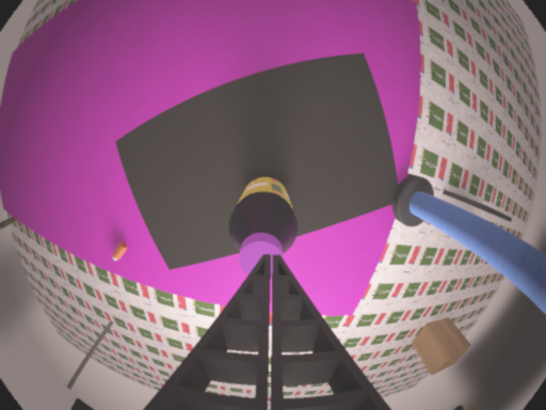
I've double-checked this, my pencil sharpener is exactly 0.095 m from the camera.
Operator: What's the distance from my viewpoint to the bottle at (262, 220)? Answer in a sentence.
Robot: I'd estimate 0.151 m.
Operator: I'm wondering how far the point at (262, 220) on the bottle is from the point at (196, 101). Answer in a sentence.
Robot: The distance is about 0.215 m.
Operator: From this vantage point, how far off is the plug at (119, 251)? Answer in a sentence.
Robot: Its depth is about 0.299 m.
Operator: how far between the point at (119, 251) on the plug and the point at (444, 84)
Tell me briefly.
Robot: approx 2.049 m
